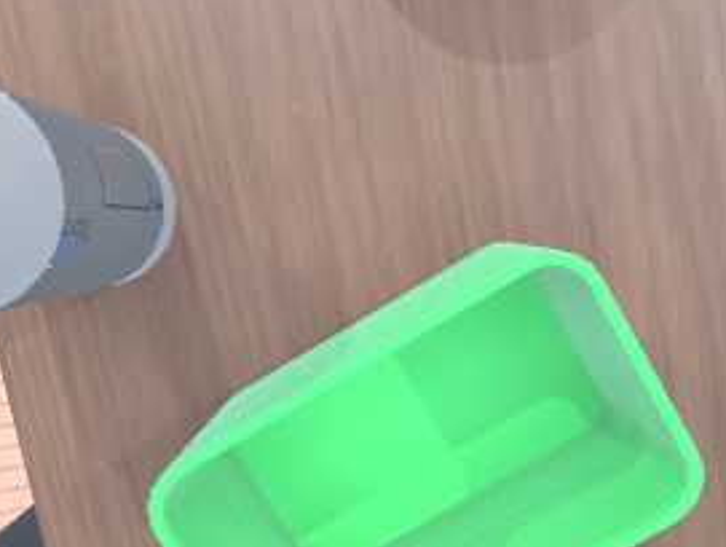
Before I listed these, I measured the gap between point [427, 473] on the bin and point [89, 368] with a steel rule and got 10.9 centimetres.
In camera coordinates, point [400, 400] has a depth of 25.3 centimetres.
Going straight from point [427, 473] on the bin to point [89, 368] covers 10.9 centimetres.
